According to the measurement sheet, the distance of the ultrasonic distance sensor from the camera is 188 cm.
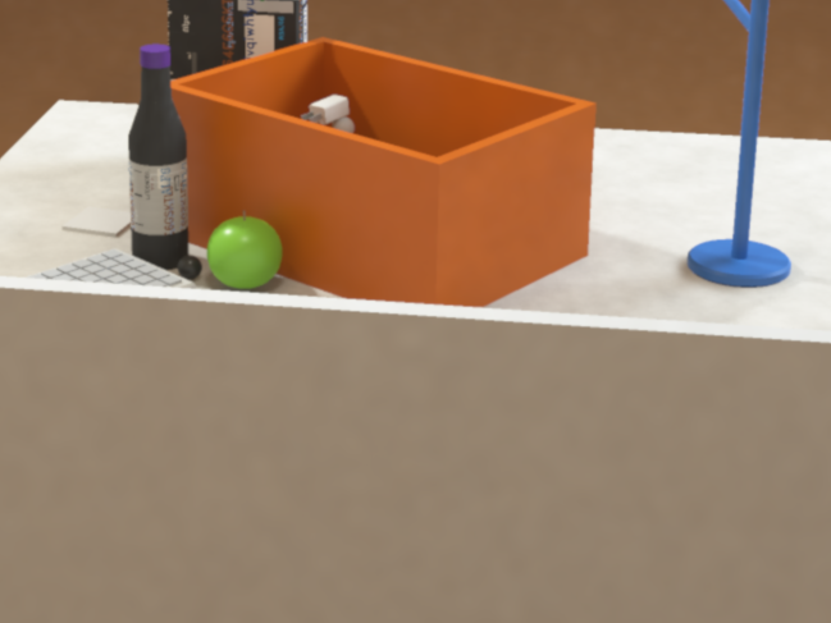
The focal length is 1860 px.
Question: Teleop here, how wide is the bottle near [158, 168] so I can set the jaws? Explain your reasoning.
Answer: Distance ≈ 189.8 cm
Opposite edges: (128, 158), (186, 156)
Size in pixels = √((186 - 128)² + (158 - 156)²) = 58 px
Real size = distance · size in pixels / focal length = 189.8 · 58 / 1860 = 5.9 cm
